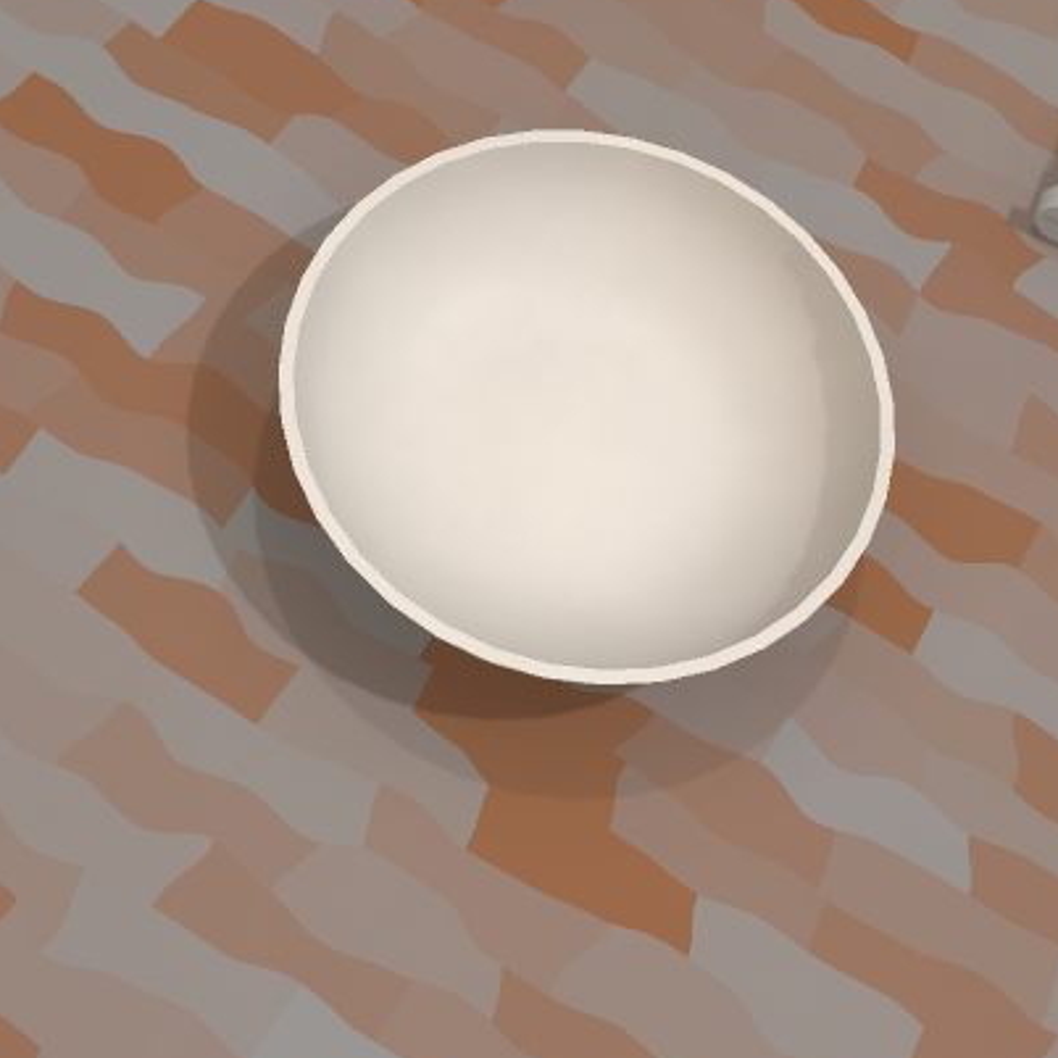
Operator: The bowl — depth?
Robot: The bowl sits 43.3 centimeters from the camera.
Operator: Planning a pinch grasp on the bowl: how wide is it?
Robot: The physical width of the bowl comes out to 13.1 centimeters.
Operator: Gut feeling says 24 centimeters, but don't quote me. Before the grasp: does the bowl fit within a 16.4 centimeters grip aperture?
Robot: Yes.
